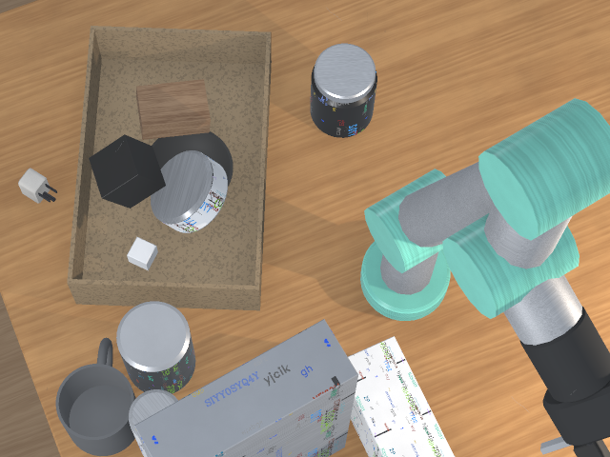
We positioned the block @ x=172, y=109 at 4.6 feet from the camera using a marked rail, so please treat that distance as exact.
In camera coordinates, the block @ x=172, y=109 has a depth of 4.6 feet.
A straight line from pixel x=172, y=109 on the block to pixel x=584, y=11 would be 1.4 feet long.
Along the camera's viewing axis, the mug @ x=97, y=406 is 4.5 feet out.
